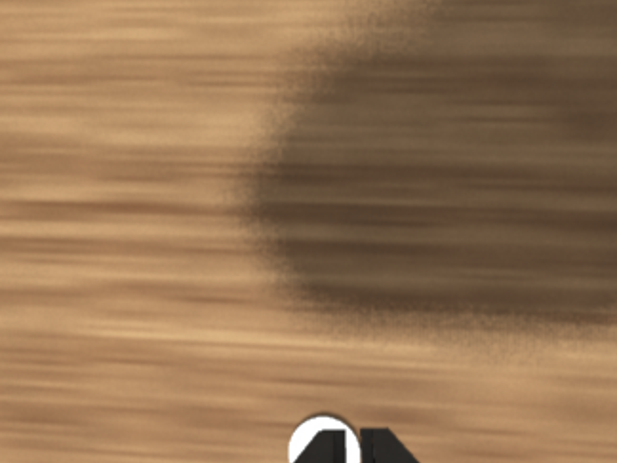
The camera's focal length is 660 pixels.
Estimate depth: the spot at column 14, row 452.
20.5 centimeters

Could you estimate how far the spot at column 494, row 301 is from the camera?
17.9 centimeters

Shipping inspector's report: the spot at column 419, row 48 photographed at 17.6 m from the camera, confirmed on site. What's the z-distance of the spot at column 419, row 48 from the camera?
That 17.6 m doesn't fit this picture. I'd estimate 17.6 centimeters.

